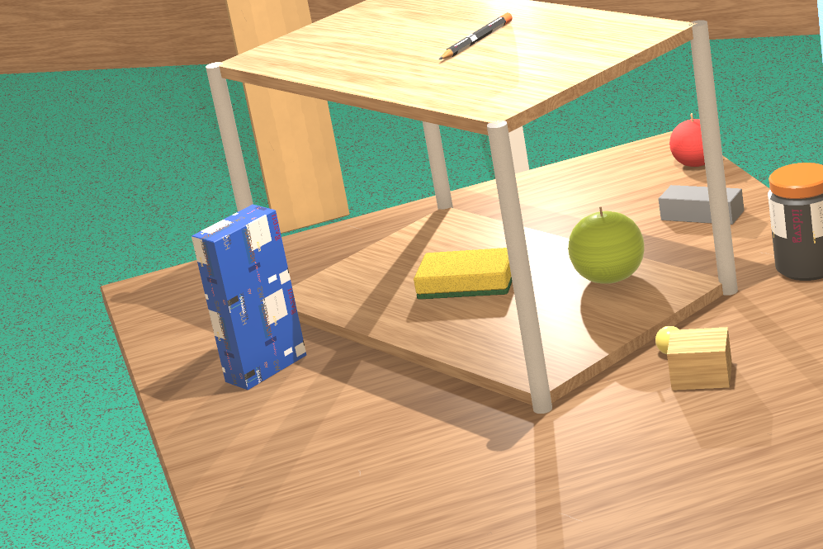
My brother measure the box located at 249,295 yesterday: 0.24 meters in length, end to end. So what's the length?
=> 0.24 meters
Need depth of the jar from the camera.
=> 2.61 meters
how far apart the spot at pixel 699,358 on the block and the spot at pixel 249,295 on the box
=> 0.63 meters
